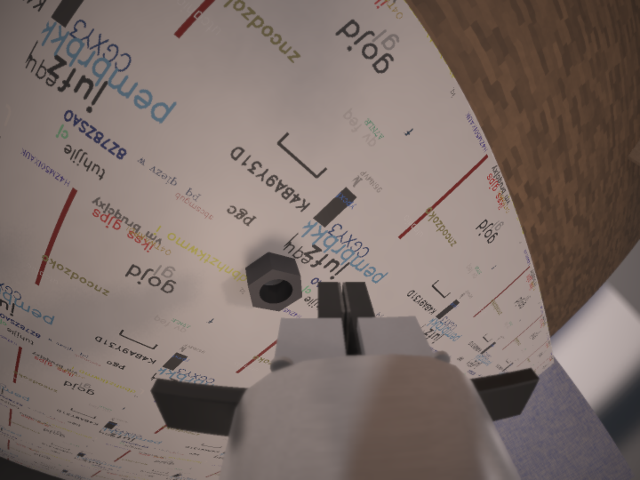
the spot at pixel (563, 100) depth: 120 centimetres
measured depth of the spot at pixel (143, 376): 23 centimetres
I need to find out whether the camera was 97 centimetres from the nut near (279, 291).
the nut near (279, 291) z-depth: 20 centimetres
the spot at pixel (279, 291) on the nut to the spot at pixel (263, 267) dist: 3 centimetres
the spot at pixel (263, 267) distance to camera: 18 centimetres
